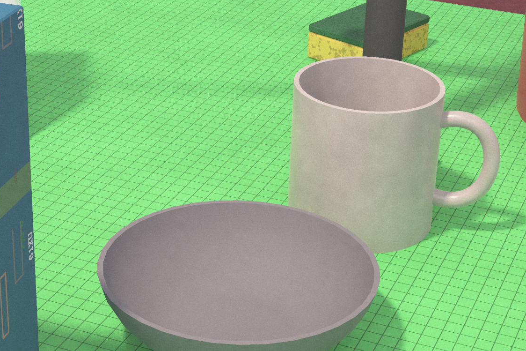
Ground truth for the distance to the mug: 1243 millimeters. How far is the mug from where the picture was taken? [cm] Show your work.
Distance from the camera = 124.3 cm (given)
There's nothing to calculate: the depth is 124.3 cm.
